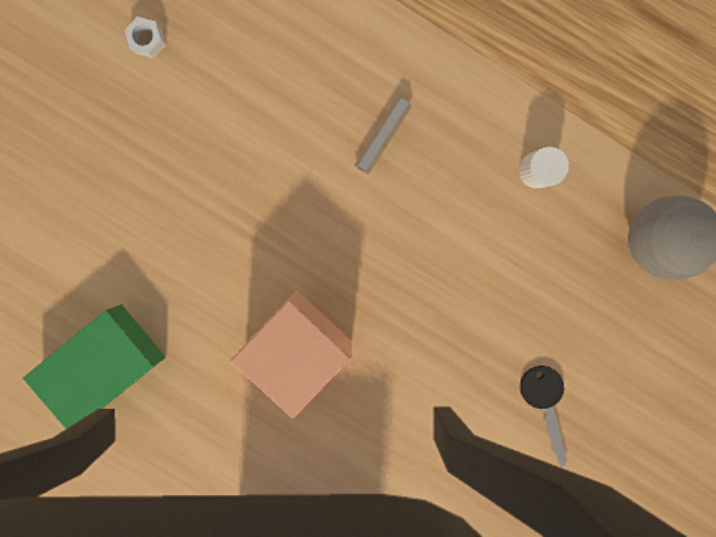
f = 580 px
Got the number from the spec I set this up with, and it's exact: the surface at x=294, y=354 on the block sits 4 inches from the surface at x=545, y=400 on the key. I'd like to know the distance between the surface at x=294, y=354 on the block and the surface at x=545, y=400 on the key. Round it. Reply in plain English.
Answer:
I'll go with the given 4 inches.
